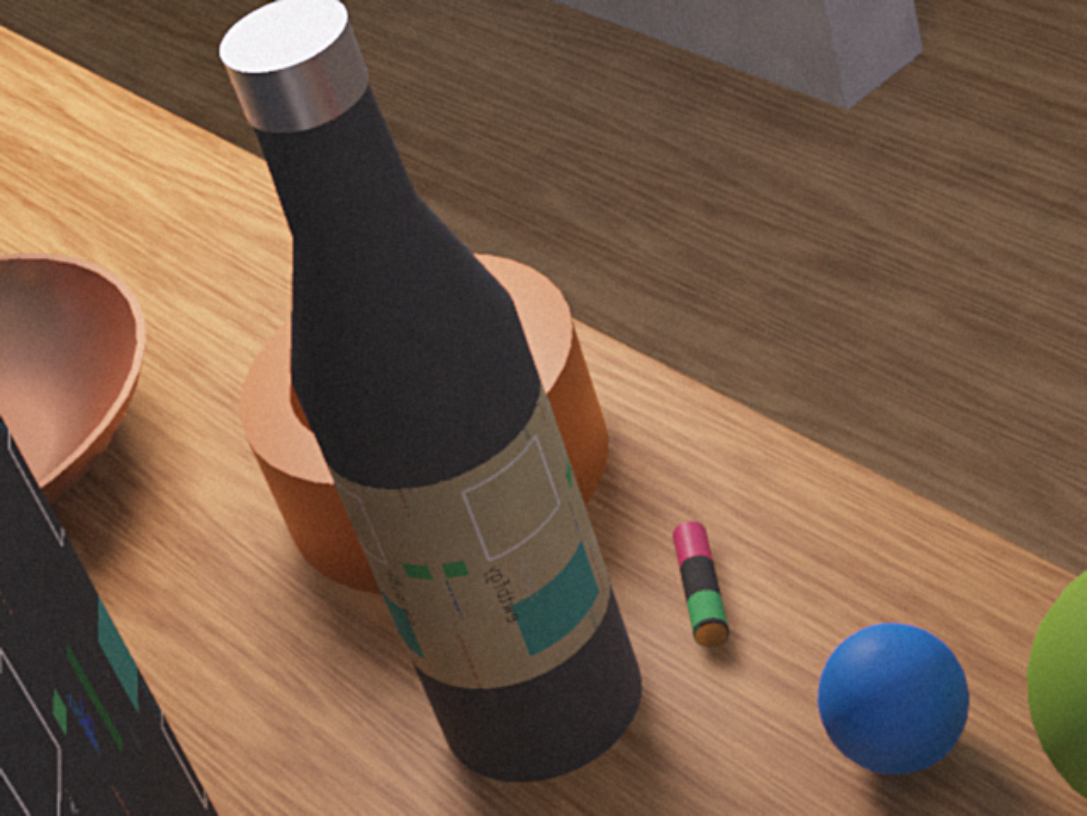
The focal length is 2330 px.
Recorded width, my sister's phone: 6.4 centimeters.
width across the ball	3.9 centimeters
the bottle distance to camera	56.9 centimeters
